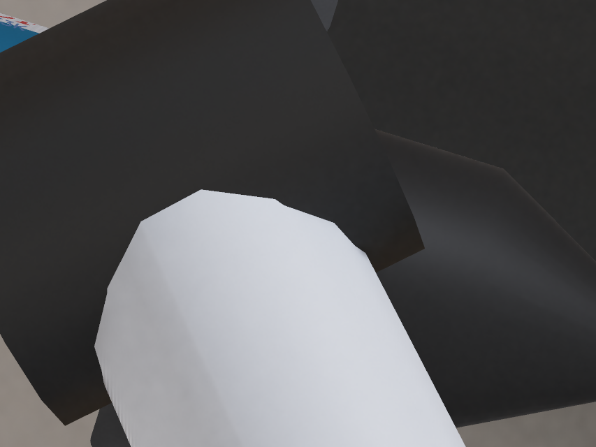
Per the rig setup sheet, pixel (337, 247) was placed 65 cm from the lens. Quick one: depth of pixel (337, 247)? 65 cm
